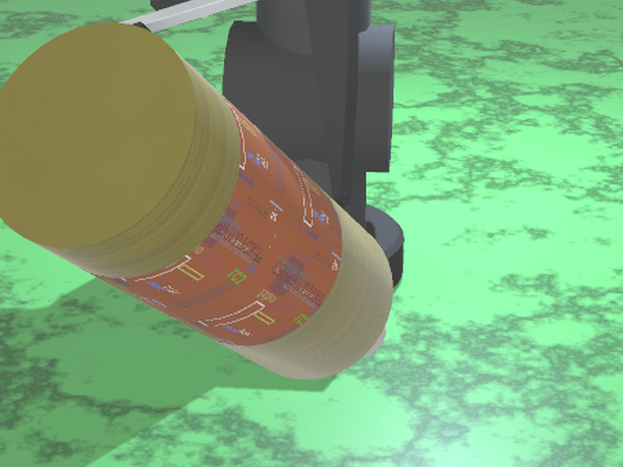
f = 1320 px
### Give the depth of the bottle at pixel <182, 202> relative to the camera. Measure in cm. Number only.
47.2

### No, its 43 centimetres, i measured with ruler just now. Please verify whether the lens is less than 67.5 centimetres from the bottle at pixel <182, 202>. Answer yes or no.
yes

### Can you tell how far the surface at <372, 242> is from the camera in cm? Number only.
60.4

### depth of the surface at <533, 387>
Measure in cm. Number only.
75.1

